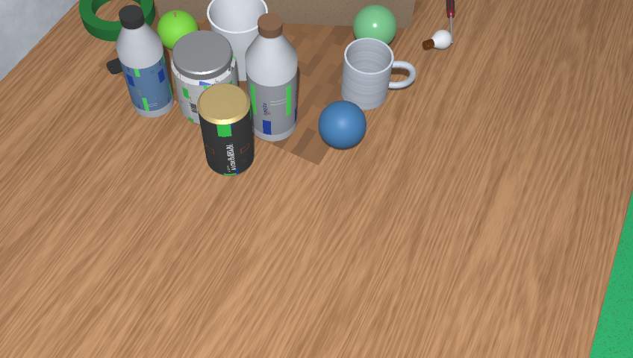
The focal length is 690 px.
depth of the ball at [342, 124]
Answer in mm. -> 922 millimetres.
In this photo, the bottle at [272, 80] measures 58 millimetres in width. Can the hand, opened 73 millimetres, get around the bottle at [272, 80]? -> Yes.
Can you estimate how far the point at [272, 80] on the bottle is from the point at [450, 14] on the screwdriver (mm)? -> 355 millimetres.
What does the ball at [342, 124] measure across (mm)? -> 59 millimetres.
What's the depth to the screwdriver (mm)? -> 1012 millimetres.
